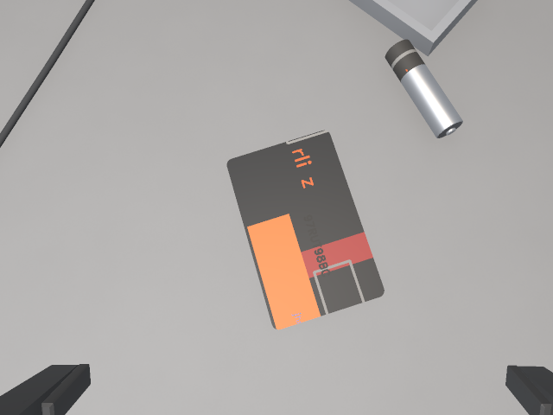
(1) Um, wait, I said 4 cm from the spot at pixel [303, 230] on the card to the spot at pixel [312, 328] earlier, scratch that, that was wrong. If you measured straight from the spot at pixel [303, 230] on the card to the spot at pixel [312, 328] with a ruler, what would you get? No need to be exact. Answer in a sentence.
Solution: Going straight from the spot at pixel [303, 230] on the card to the spot at pixel [312, 328] covers 5 cm.
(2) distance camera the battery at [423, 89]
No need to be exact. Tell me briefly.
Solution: The depth of the battery at [423, 89] is 20 cm.
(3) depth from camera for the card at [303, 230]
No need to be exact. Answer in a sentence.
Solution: The z-distance from the camera to the card at [303, 230] is 21 cm.
